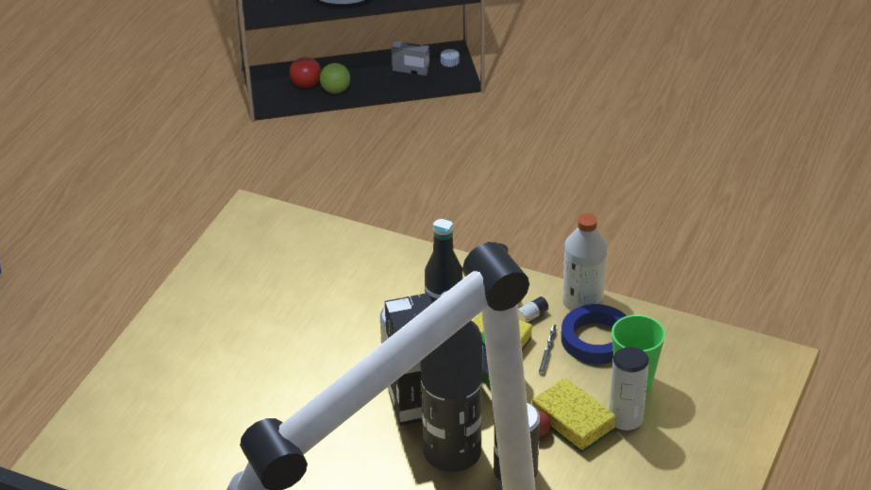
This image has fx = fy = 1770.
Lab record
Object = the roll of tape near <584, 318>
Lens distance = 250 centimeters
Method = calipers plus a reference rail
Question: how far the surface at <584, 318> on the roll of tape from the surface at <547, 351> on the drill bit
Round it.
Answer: ~8 centimeters

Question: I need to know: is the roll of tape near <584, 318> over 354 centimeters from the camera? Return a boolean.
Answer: false

